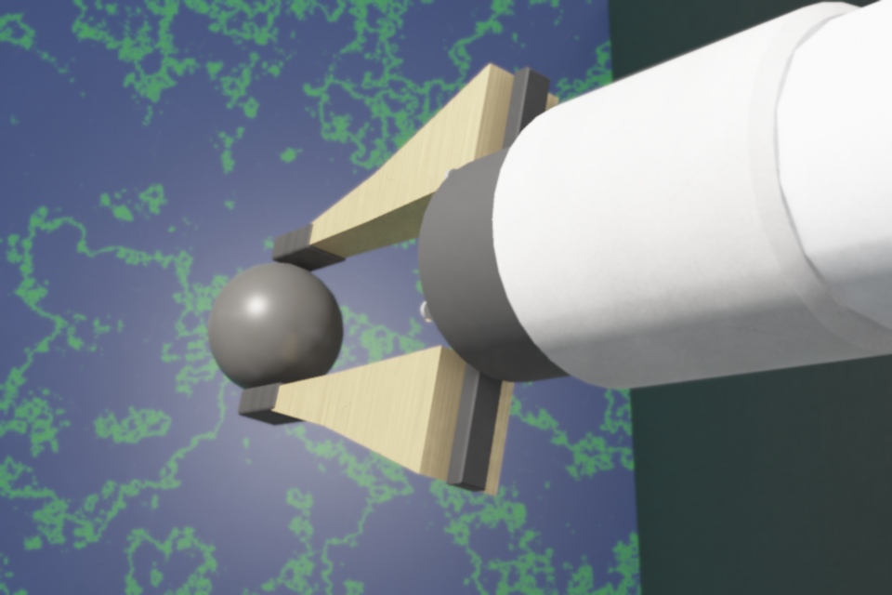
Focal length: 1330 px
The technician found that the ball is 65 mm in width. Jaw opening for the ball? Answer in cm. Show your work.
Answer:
Real size = 6.5 cm (from the question)
No estimate is needed, so the answer is 6.5 cm.
